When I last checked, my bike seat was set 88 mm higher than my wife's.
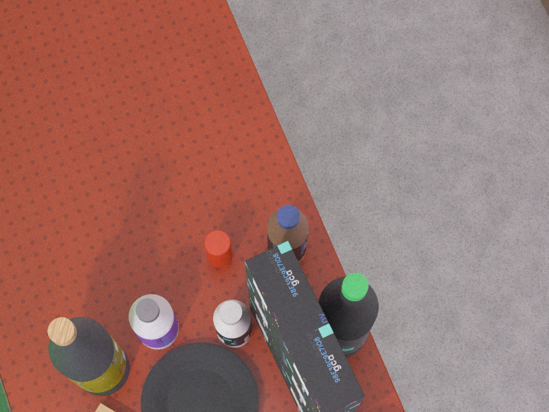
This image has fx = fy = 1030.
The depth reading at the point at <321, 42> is 2657 mm.
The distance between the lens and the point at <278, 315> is 1199 mm.
